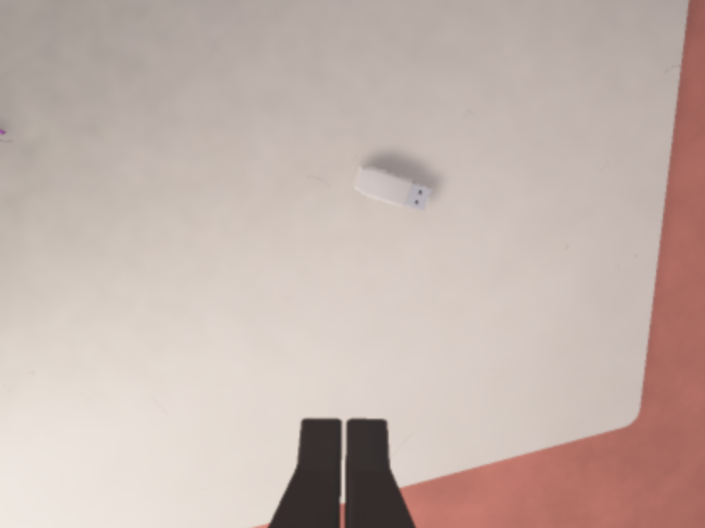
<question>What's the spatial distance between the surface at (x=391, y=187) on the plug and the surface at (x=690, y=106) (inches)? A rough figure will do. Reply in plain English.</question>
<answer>Roughly 7 inches.</answer>
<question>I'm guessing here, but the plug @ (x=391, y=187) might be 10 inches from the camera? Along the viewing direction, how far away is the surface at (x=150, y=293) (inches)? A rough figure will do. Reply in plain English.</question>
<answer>9 inches, roughly.</answer>
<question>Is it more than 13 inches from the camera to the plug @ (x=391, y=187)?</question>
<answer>no</answer>
